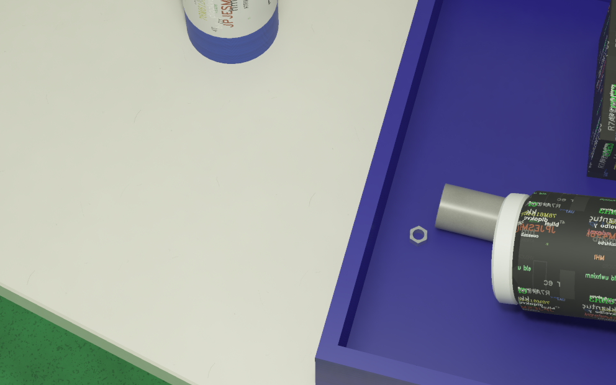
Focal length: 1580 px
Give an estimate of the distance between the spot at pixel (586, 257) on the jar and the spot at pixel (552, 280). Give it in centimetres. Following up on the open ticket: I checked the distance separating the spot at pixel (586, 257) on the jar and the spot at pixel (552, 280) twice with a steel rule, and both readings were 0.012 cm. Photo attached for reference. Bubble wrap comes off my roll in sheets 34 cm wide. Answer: 0.012 cm can't be right. It looks like about 3 cm.
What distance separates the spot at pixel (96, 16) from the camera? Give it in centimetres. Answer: 130 cm
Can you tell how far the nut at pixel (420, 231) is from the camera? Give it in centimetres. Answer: 121 cm
